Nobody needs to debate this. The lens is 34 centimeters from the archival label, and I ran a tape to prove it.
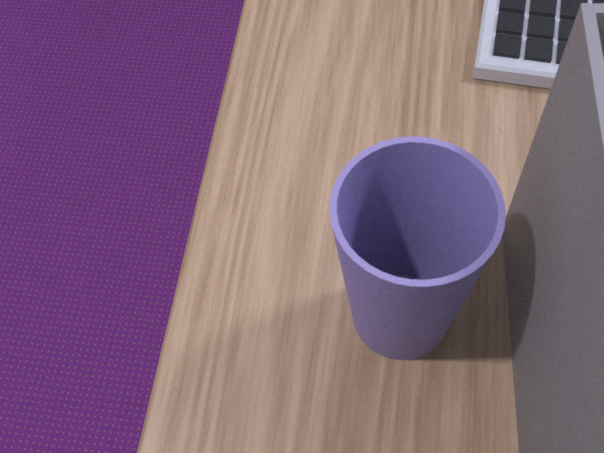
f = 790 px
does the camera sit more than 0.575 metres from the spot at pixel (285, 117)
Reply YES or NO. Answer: NO
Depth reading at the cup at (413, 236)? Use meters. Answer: Approx. 0.397 metres
